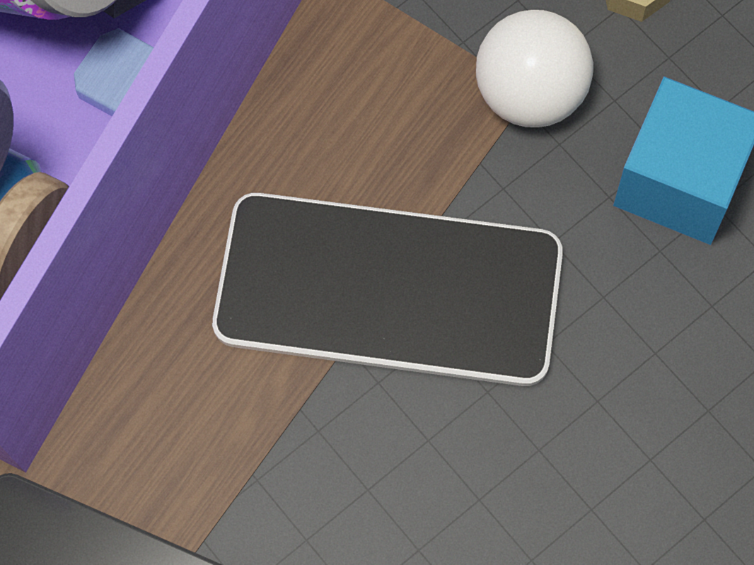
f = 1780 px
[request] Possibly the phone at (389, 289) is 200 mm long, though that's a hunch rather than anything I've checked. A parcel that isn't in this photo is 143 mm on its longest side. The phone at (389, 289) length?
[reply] About 161 mm.
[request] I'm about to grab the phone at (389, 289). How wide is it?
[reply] Somewhere near 78 mm.
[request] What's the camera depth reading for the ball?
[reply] Depth: 838 mm.
